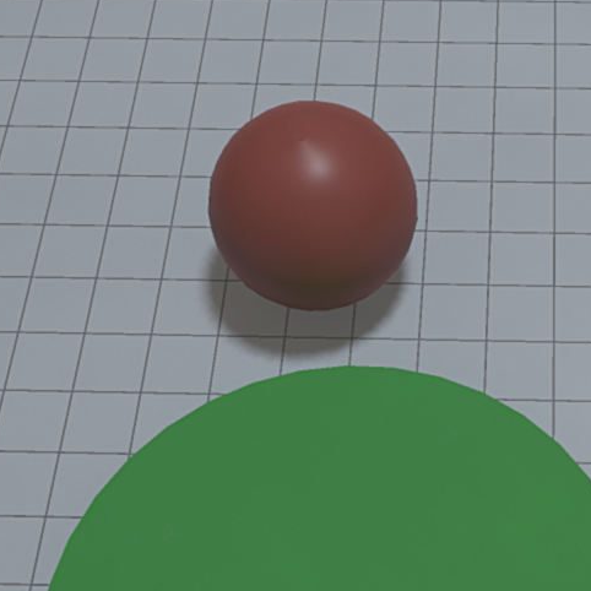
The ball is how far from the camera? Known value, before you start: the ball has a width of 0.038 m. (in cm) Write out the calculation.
Actual size ≈ 3.8 cm (as stated)
Edges: (238, 130), (387, 280)
Size in pixels = √((387 - 238)² + (280 - 130)²) = 211 px
Focal length ≈ 1320 px
Distance from the camera = focal length · actual size / size in pixels = 1320 · 3.8 / 211 = 23.8 cm
